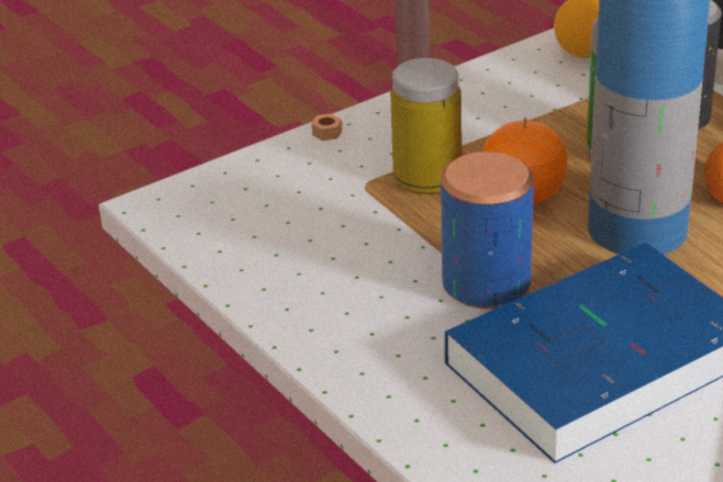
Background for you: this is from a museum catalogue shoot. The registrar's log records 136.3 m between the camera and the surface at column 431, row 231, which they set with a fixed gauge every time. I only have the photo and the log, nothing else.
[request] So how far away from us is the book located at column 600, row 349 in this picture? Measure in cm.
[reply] 116.6 centimeters
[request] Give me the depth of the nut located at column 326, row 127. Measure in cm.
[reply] 148.7 centimeters
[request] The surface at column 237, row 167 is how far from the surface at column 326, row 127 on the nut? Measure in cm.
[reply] 9.4 centimeters
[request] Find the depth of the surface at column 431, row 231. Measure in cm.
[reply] Roughly 136.3 centimeters. The 136.3 m figure must have the wrong number or unit.
